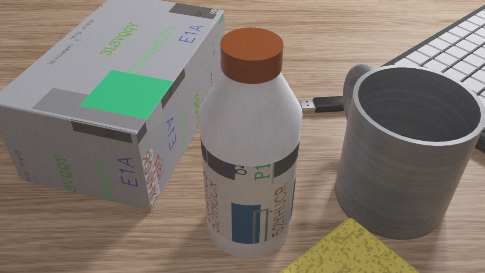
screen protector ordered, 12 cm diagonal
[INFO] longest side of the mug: 11.3 cm.
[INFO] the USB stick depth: 39.6 cm.
